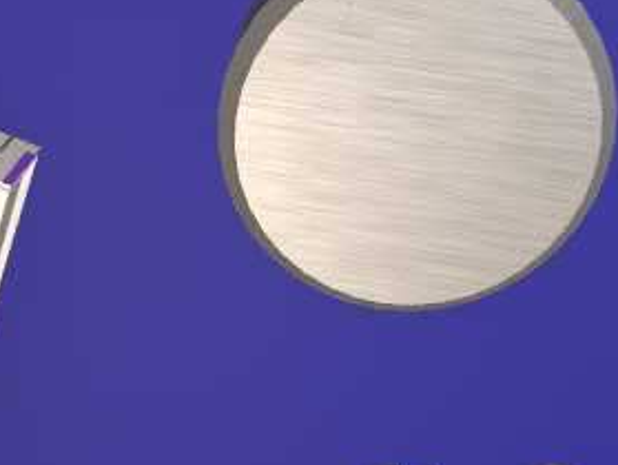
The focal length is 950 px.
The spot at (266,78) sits 19.8 cm from the camera.
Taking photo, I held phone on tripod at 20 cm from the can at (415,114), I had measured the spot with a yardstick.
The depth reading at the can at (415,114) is 20 cm.
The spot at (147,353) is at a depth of 26.8 cm.
